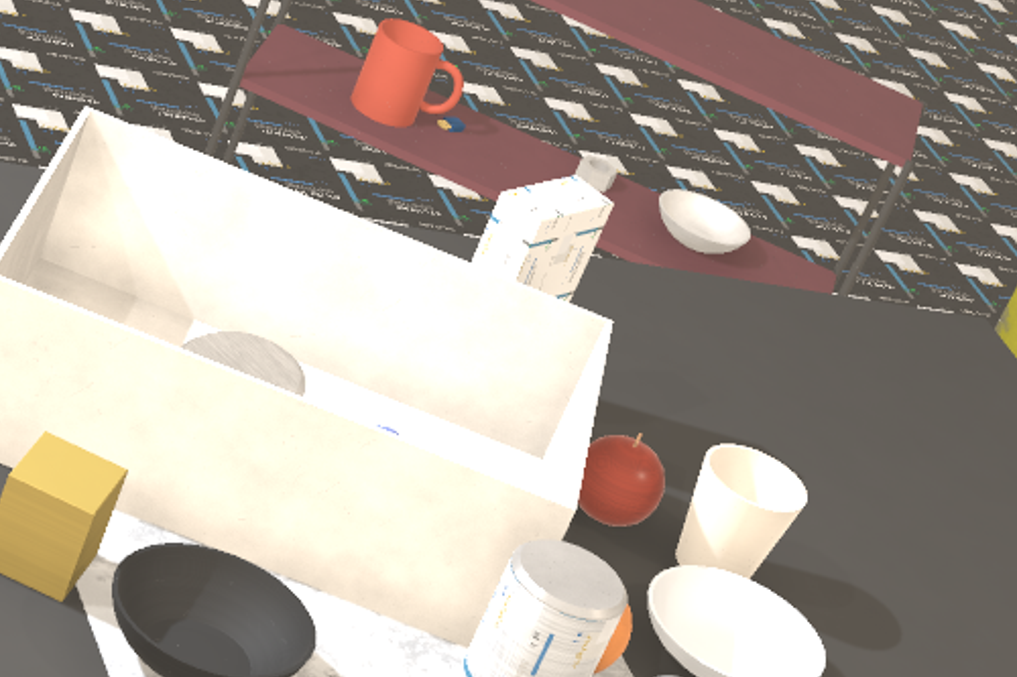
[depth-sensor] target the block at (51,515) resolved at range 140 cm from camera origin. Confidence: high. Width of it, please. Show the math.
Depth = 140.0 cm (your figure)
Endpoints: (2, 492), (100, 538)
Span in pixels = √((100 − 2)² + (538 − 492)²) = 108 px
Focal length ≈ 3090 px
Actual span = depth × span in pixels / focal length = 140.0 × 108 / 3090 = 4.9 cm
